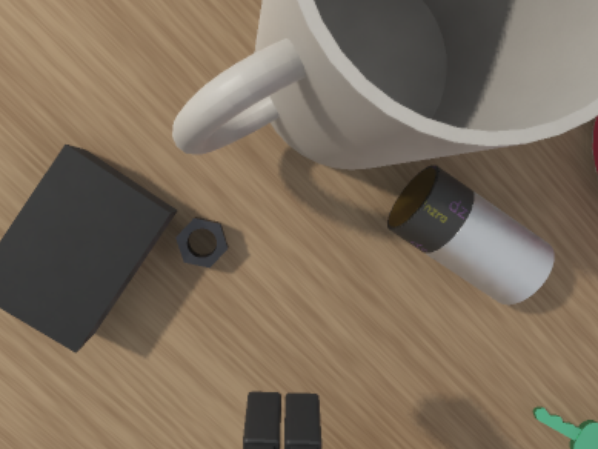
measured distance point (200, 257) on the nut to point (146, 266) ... 1 inch
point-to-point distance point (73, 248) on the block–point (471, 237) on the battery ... 6.1 inches
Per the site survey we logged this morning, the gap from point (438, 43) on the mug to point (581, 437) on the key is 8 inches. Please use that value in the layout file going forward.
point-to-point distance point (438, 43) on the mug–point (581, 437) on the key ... 8 inches
